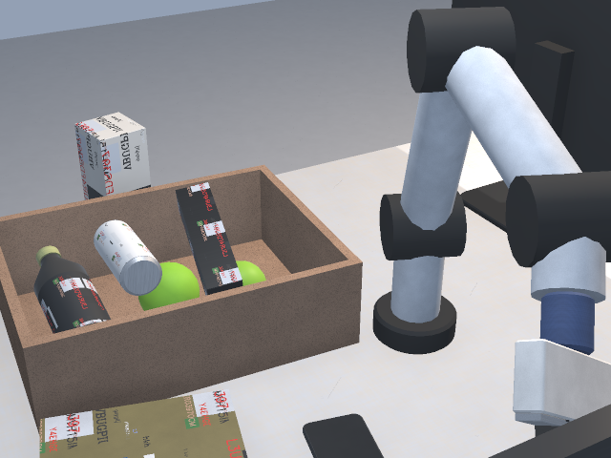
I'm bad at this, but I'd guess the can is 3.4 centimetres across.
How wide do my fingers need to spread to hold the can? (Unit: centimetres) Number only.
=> 5
